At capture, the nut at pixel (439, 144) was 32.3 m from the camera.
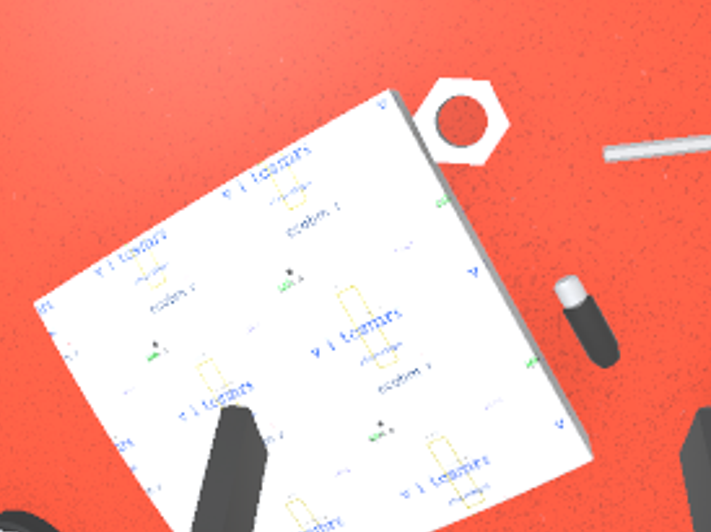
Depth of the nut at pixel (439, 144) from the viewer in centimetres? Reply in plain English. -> It looks closer to 32.3 centimetres, so I'd double-check that 32.3 m.
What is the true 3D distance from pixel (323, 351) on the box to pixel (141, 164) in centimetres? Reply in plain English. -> Close to 14.1 centimetres.
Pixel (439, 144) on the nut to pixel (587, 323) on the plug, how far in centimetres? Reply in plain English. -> roughly 11 centimetres
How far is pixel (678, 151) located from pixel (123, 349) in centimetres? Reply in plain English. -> Roughly 29.8 centimetres.
